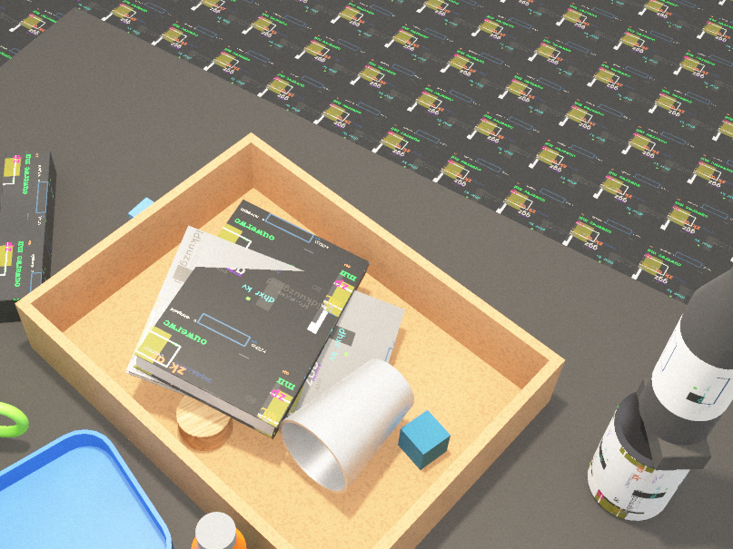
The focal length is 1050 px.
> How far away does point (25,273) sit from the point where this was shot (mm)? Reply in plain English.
The camera is 1012 mm from point (25,273).
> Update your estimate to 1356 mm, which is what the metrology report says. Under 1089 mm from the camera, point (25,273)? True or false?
False
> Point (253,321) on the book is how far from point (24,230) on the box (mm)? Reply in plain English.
Straight line: 364 mm.
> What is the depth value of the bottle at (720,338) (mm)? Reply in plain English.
It's 963 mm away.
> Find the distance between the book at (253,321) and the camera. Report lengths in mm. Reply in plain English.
It's 1274 mm away.
